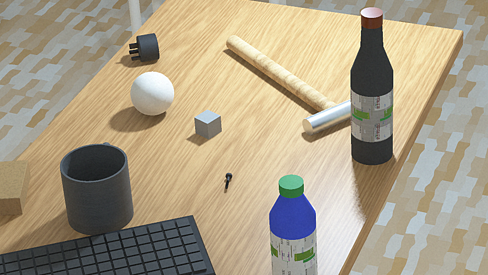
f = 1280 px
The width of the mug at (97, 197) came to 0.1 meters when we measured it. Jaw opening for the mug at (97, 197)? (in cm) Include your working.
True size = 10.0 cm (given)
There's nothing to calculate: the width is 10.0 cm.
